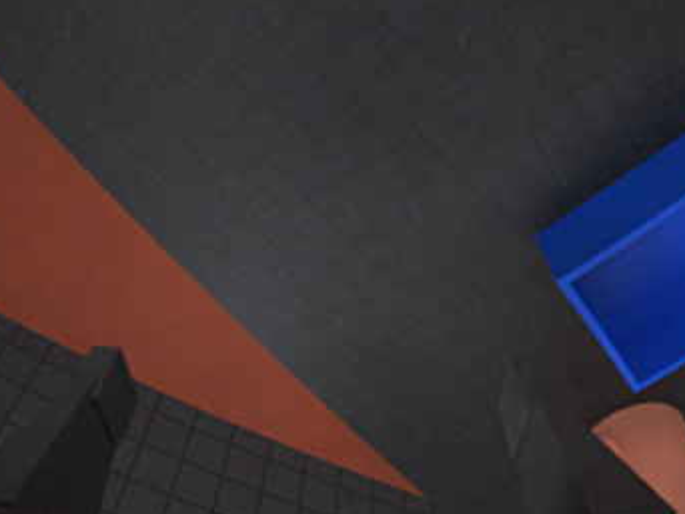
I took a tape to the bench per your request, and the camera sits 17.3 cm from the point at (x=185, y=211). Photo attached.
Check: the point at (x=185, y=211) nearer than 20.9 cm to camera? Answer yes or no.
yes
